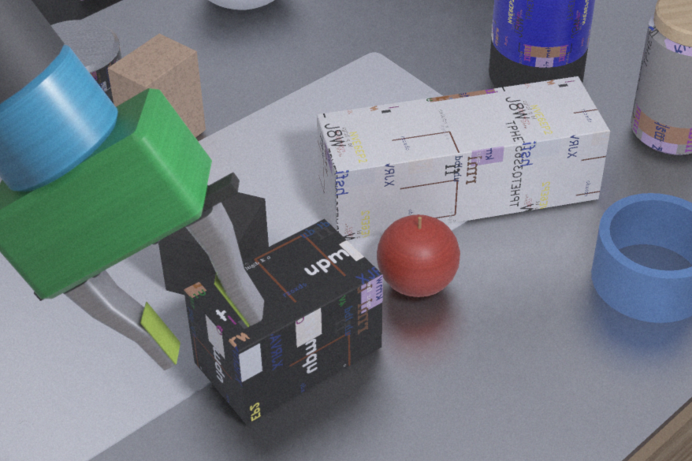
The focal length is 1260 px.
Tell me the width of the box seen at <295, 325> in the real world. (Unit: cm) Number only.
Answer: 10.3
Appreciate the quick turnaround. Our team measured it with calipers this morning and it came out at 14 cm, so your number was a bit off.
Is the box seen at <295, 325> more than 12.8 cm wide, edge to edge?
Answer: Yes.
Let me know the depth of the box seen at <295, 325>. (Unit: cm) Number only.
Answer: 114.3
